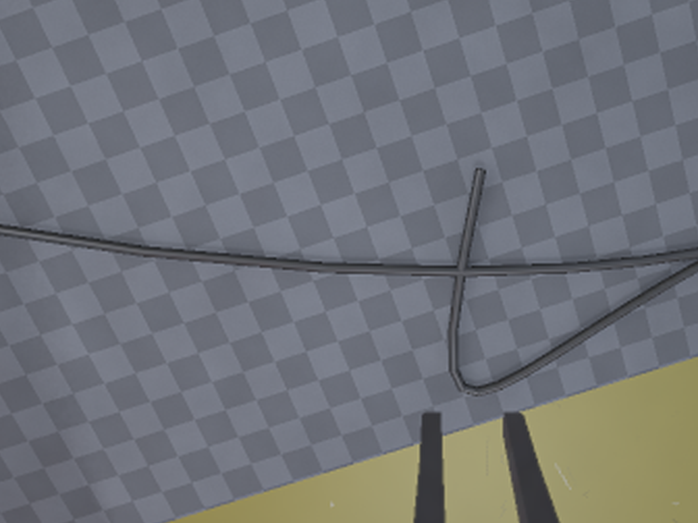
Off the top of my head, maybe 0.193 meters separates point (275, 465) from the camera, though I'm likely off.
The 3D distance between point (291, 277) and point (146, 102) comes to 0.095 meters.
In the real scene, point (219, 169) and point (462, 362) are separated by 0.142 meters, point to point.
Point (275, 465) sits 0.309 meters from the camera.
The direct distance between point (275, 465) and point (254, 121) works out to 0.169 meters.
